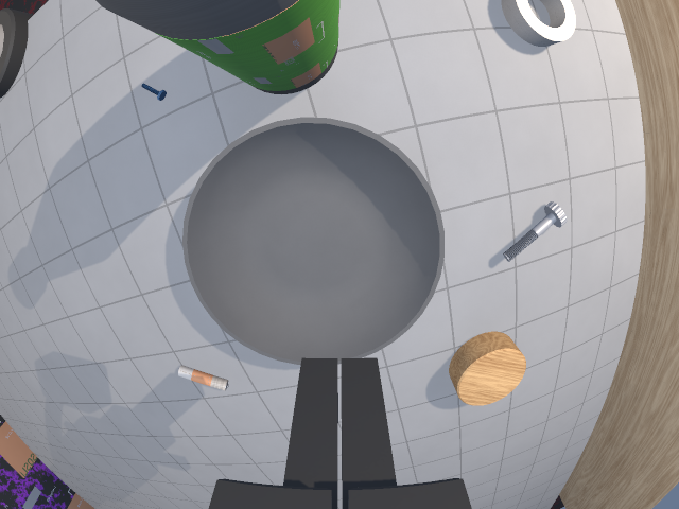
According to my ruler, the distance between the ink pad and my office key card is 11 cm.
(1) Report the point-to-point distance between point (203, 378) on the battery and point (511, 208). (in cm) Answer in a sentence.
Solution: Between point (203, 378) on the battery and point (511, 208), the distance is 27.5 cm.
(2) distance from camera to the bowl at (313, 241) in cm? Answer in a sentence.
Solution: The distance from the camera to the bowl at (313, 241) is 20 cm.
